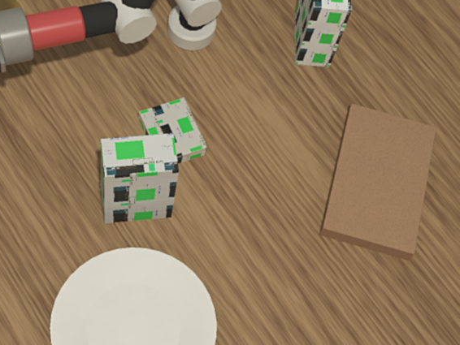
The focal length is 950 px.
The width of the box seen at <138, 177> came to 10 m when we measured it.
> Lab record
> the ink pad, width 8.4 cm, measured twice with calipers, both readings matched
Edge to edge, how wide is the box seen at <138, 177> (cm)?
10 m can't be right. It looks like about 10 cm.
